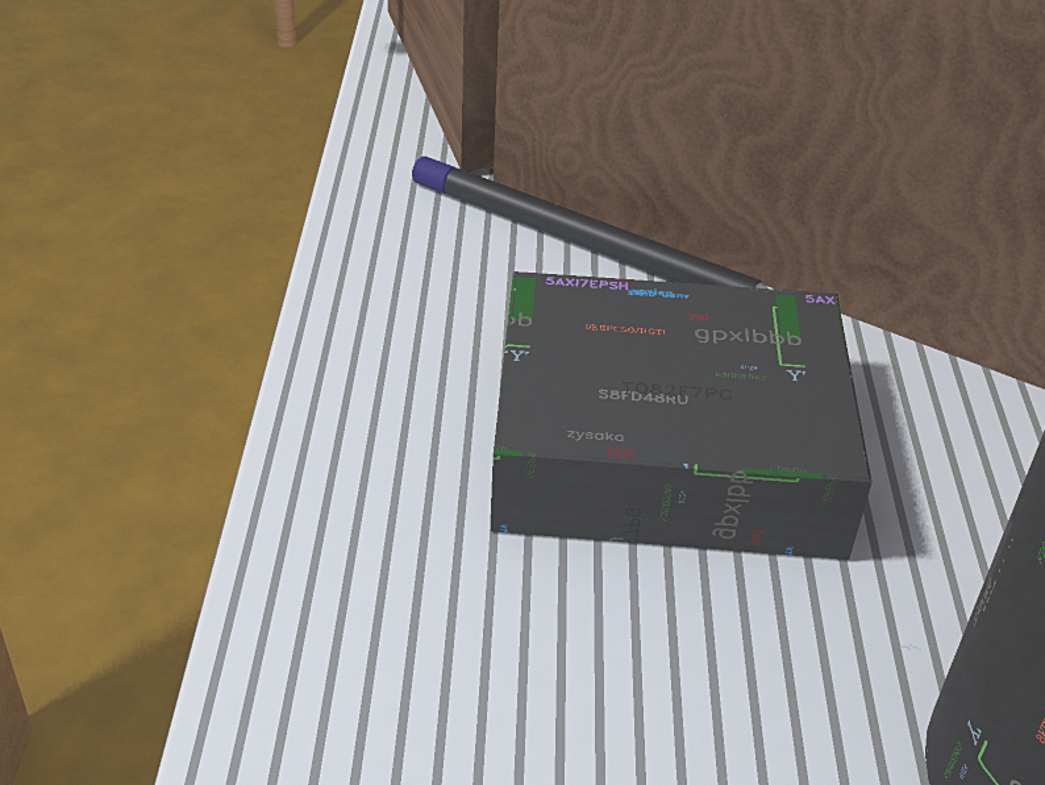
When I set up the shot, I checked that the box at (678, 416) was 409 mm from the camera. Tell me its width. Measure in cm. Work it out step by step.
Depth = 40.9 cm (as stated)
Endpoints: (498, 399), (860, 428)
Size in pixels = √((860 - 498)² + (428 - 399)²) = 363 px
Focal length ≈ 1380 px
Physical size = depth × size in pixels / focal length = 40.9 × 363 / 1380 = 10.8 cm
